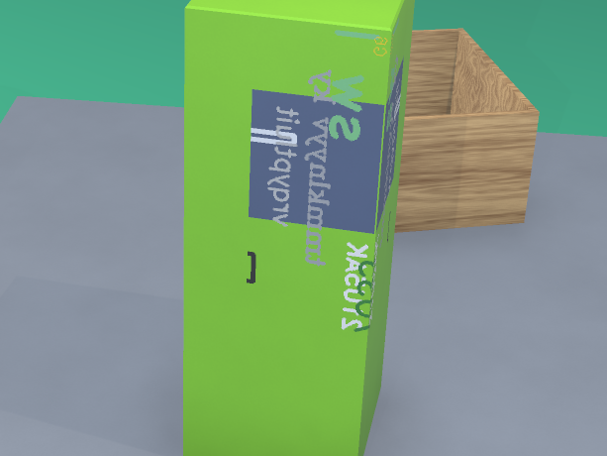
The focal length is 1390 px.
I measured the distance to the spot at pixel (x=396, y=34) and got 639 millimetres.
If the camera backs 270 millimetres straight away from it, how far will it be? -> 909 millimetres
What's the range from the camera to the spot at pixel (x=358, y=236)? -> Approx. 670 millimetres
